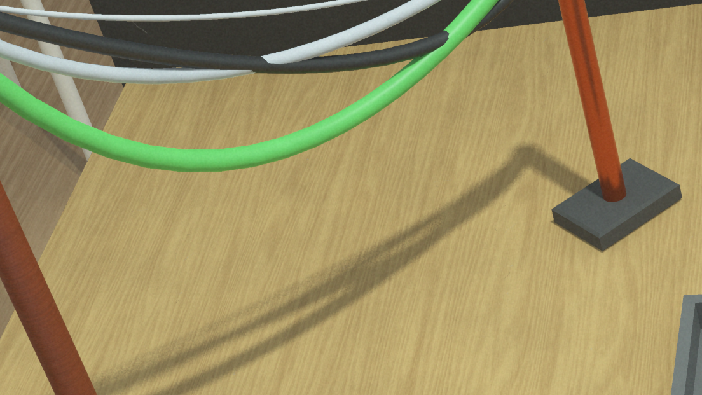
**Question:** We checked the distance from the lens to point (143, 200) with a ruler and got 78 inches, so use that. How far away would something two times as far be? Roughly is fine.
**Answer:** That comes to 156 inches.

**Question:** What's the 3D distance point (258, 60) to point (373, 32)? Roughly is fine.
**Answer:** It comes to 4 inches.

